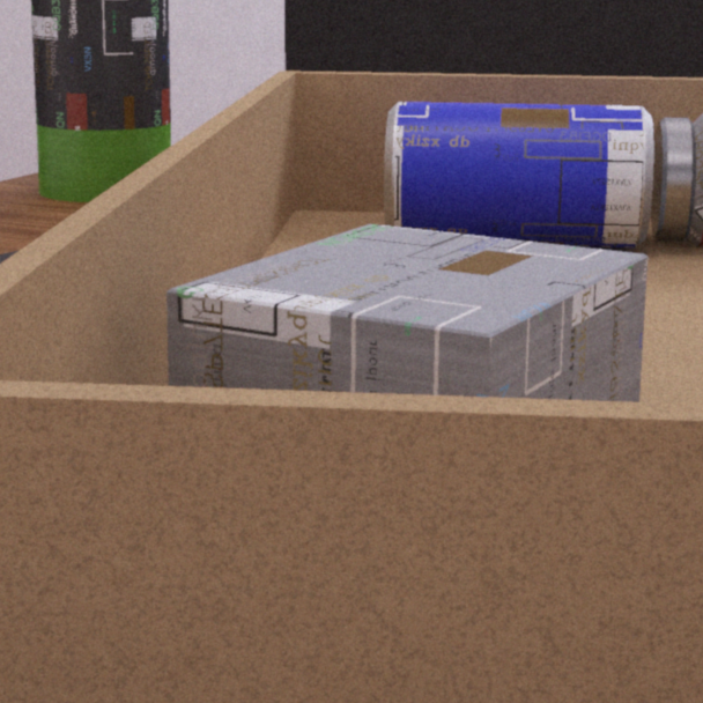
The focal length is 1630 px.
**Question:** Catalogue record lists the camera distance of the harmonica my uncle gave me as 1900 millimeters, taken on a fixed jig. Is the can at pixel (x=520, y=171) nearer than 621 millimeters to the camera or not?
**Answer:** nope

